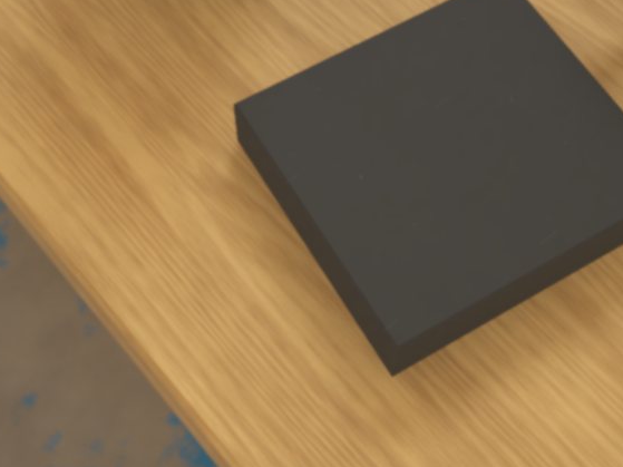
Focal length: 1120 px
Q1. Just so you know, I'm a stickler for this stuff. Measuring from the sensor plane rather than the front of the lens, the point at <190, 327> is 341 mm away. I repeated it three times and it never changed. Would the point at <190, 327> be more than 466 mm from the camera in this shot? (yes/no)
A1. No

